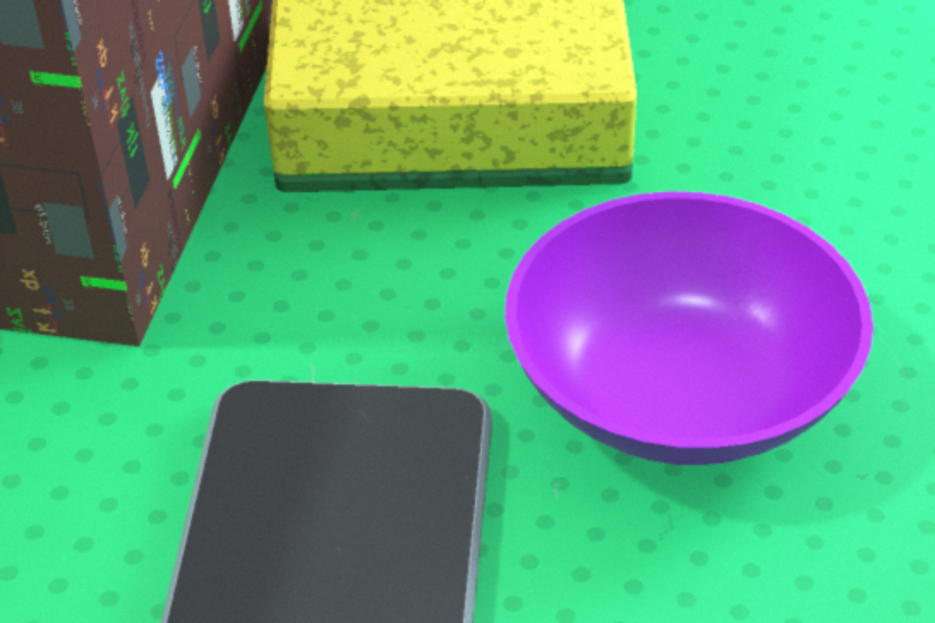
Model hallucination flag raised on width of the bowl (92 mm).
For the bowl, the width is 96 mm.
